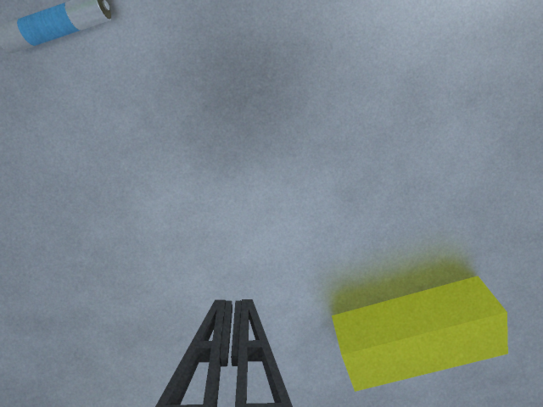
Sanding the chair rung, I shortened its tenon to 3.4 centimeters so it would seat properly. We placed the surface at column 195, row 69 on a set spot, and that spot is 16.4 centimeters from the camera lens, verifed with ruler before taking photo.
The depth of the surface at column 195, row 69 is 16.4 centimeters.
